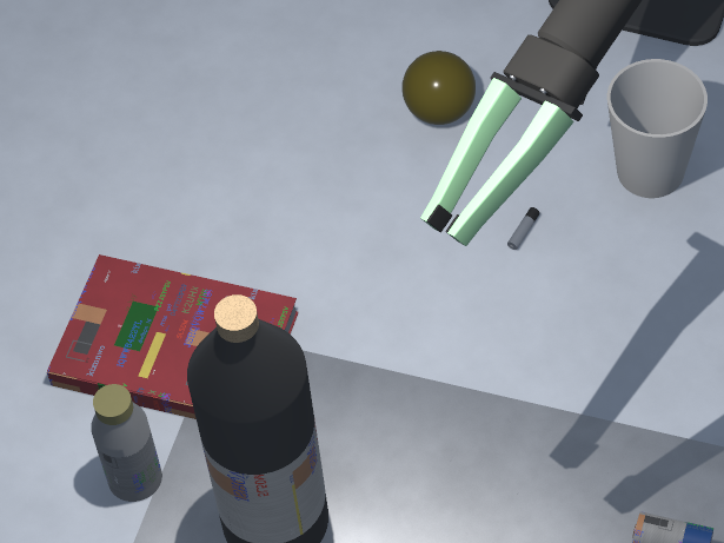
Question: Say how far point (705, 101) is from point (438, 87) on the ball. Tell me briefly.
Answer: About 0.8 feet apart.

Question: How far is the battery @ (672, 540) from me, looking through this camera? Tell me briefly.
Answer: 5.6 feet, roughly.

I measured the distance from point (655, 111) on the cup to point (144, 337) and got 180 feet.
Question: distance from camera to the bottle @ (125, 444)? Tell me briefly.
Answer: Looks like 5.6 feet.

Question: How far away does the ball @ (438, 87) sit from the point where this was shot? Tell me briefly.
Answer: 6.4 feet from the camera.

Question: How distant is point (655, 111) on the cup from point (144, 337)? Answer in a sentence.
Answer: Roughly 1.6 feet. The 180 feet figure must have the wrong number or unit.

